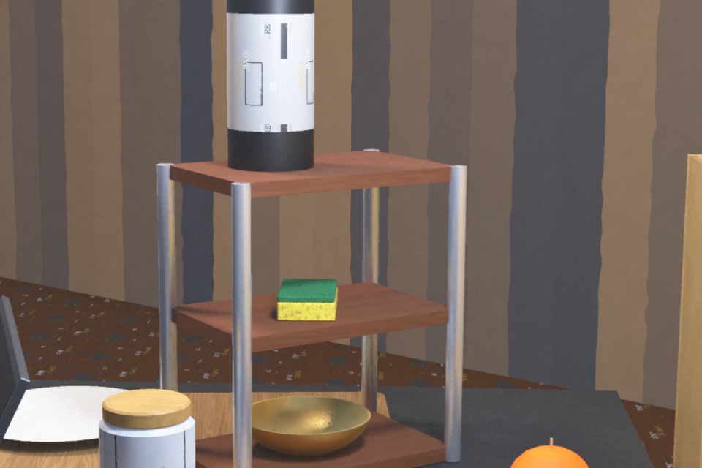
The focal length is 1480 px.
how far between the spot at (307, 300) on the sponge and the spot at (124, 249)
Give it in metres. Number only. 3.76
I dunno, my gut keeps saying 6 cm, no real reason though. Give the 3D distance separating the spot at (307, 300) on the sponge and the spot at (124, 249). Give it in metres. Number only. 3.76
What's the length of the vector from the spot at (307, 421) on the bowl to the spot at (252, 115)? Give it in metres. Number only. 0.36
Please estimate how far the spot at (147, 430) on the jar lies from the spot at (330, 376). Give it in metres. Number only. 2.99
